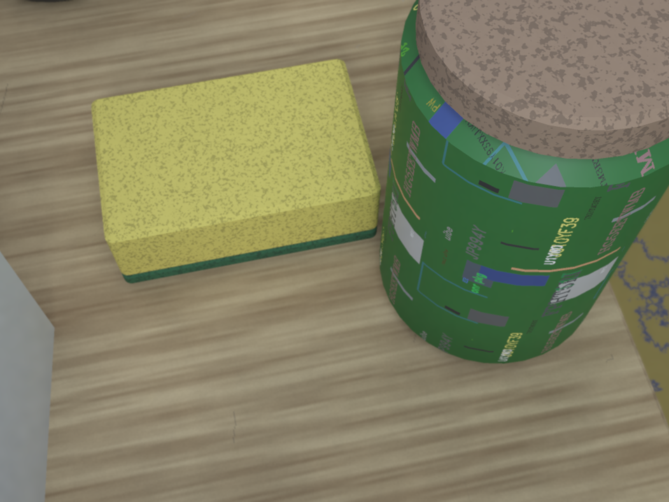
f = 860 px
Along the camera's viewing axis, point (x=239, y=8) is 39.3 cm out.
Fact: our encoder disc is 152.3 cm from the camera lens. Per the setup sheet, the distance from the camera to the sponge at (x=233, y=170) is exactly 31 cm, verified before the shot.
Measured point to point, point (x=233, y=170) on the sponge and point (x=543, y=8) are 13.9 cm apart.
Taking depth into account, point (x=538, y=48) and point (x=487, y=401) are 14.6 cm apart.
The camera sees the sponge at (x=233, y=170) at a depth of 31 cm.
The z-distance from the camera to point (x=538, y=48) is 19.8 cm.
